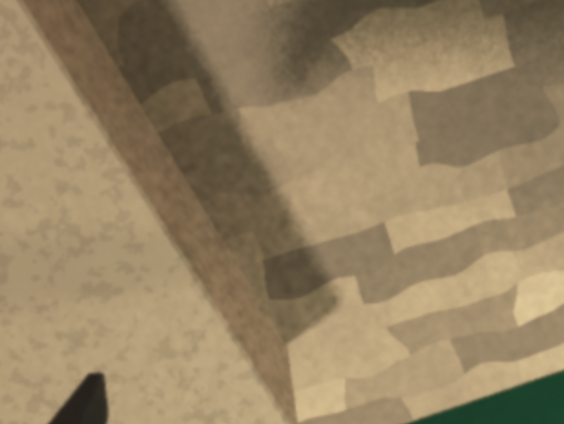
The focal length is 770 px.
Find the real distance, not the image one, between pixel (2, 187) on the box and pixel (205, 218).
approximately 58 mm

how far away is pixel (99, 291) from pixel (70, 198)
approximately 22 mm

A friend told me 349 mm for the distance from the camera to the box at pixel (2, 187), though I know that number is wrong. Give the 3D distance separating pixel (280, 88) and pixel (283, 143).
approximately 15 mm

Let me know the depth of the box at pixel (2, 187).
approximately 156 mm

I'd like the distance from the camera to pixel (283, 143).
approximately 200 mm

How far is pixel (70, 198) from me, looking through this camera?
approximately 158 mm

